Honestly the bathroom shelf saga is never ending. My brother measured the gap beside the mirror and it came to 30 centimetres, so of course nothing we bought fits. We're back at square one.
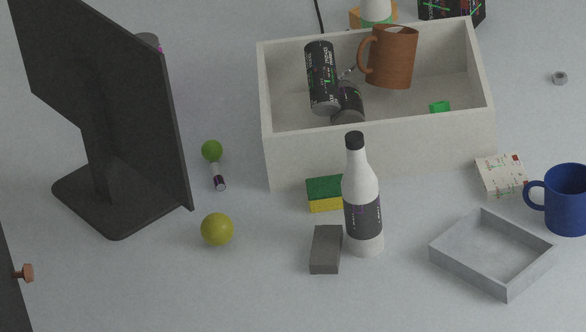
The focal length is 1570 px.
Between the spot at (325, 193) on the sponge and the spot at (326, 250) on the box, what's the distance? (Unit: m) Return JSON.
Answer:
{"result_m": 0.13}
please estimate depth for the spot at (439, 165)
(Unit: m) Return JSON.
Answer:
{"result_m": 2.73}
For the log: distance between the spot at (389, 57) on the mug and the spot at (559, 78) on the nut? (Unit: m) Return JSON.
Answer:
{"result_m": 0.33}
